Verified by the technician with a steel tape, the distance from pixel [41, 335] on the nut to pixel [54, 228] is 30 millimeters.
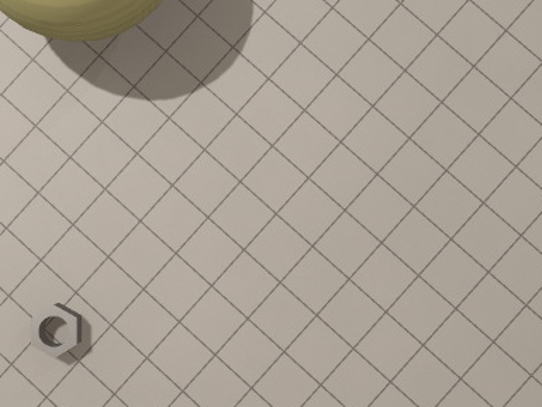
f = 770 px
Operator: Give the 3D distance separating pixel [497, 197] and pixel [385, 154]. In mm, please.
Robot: 33
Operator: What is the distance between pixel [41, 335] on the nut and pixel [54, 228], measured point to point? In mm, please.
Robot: 30
